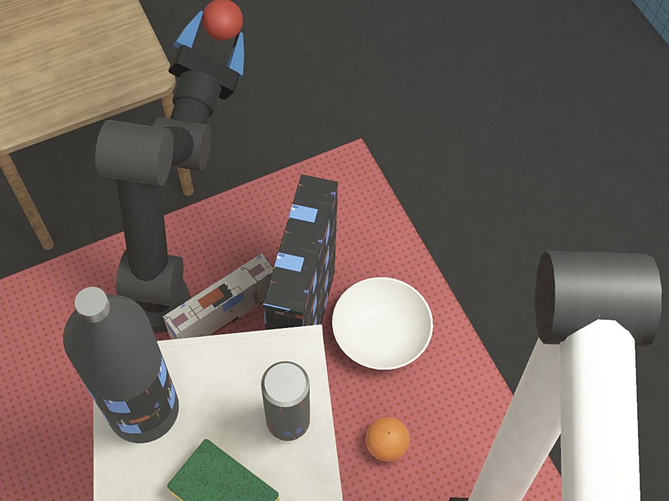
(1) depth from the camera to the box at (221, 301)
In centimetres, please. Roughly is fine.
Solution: 148
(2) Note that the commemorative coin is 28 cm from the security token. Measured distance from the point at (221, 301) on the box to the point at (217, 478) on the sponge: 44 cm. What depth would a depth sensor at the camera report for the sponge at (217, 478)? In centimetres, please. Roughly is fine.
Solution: 119
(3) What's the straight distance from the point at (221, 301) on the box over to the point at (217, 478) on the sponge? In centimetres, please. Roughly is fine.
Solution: 44
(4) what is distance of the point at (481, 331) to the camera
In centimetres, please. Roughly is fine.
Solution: 253
